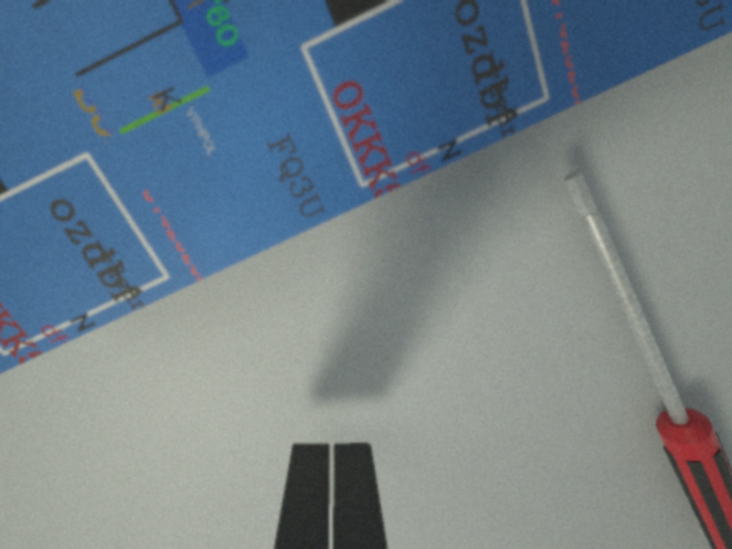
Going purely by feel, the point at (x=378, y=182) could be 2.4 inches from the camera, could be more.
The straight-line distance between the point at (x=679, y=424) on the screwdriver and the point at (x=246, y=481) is 4.9 inches.
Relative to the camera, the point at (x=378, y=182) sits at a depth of 2.5 inches.
